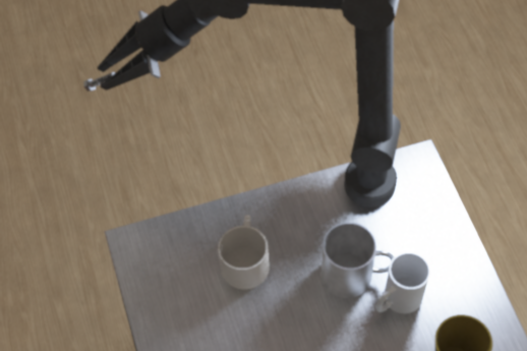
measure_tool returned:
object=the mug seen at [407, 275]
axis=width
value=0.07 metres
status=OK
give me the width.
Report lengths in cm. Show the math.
Actual size = 7.0 cm (given)
There's nothing to calculate: the width is 7.0 cm.
